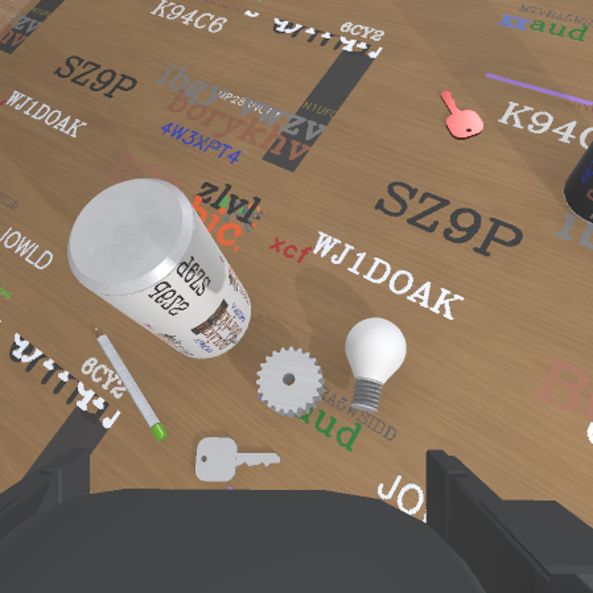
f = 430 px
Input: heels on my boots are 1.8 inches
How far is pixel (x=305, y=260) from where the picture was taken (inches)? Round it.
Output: 13 inches
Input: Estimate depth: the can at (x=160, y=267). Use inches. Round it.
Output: 8 inches
